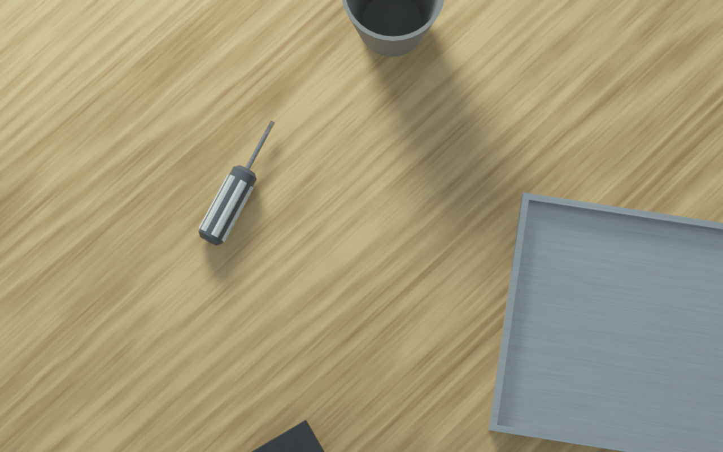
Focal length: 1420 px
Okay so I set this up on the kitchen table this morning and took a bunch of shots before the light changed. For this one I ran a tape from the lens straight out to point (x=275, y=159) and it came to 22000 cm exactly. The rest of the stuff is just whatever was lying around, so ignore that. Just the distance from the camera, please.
It looks closer to 106.3 cm, so I'd double-check that 22000 cm.
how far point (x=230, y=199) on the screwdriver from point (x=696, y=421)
~37.5 cm
